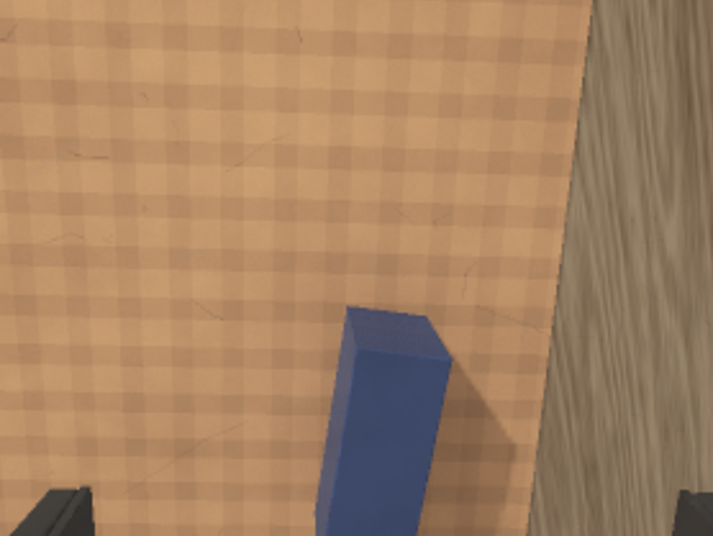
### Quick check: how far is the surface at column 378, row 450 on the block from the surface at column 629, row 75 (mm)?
~171 millimeters

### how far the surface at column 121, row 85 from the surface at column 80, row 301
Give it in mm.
~86 millimeters

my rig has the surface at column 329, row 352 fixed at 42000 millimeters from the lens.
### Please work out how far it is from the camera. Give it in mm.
I think there's been a mix-up: it looks like 282 millimeters, not 42000 millimeters.

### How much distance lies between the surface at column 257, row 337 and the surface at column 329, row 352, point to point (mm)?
~30 millimeters

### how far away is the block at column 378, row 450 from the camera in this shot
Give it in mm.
~236 millimeters

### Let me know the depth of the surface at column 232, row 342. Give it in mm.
~278 millimeters

